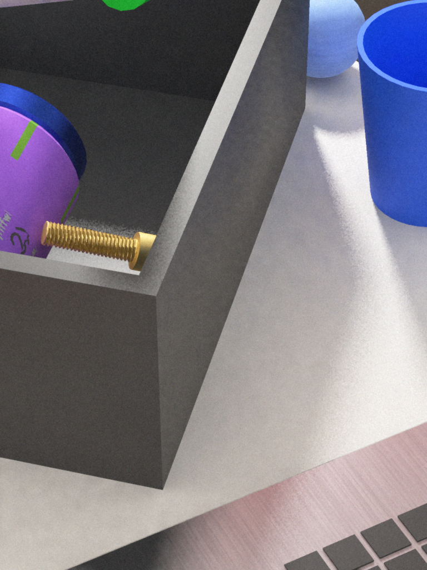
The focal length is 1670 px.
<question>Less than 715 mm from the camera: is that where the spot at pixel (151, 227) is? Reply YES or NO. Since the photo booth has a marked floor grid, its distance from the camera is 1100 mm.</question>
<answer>NO</answer>
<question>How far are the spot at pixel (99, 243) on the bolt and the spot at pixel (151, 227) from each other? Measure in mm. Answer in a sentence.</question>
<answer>The Euclidean distance from the spot at pixel (99, 243) on the bolt to the spot at pixel (151, 227) measures 118 mm.</answer>
